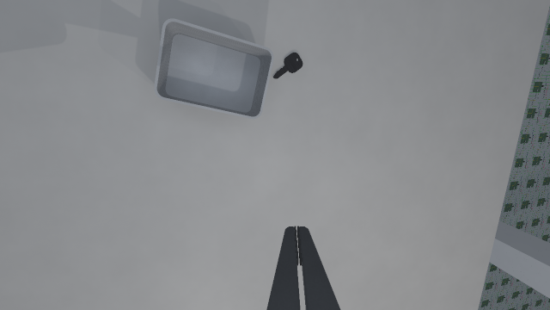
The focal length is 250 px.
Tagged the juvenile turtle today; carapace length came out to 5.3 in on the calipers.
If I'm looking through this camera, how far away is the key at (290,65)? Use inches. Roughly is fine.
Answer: 14 in
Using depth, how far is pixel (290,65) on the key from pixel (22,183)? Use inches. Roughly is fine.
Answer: 15 in
